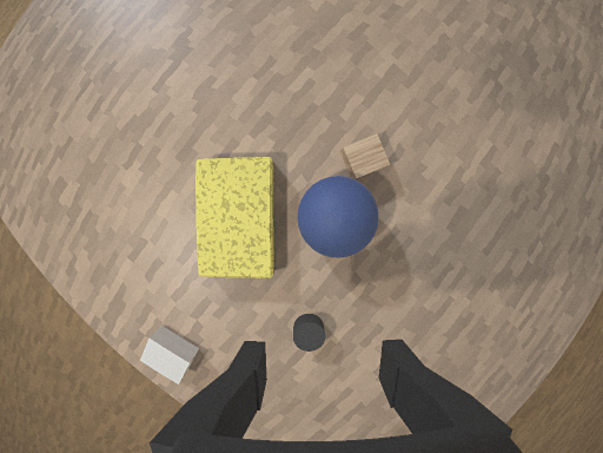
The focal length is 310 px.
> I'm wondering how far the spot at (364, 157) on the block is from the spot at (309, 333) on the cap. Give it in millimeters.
164 millimetres
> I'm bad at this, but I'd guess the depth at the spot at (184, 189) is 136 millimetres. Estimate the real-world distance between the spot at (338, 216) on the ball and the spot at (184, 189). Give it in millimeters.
155 millimetres
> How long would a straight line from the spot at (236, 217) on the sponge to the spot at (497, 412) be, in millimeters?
417 millimetres
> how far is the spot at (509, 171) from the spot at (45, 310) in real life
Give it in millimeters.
1651 millimetres
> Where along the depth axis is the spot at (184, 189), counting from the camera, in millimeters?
282 millimetres
